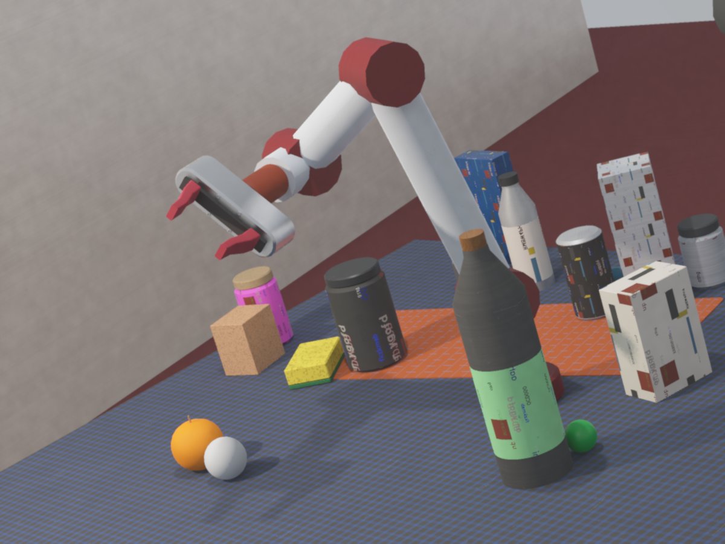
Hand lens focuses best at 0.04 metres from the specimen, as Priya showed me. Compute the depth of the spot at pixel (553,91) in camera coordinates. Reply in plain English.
The camera is 7.64 metres from the spot at pixel (553,91).

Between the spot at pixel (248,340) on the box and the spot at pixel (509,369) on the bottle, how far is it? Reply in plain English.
approx 0.76 metres

